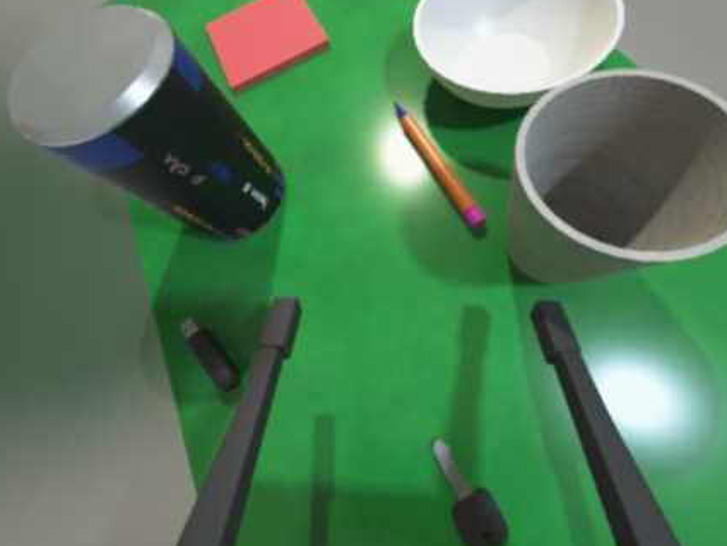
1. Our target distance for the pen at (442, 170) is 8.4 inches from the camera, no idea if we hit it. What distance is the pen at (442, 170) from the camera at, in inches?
7.7 inches.
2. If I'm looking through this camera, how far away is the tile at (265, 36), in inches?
10.7 inches.
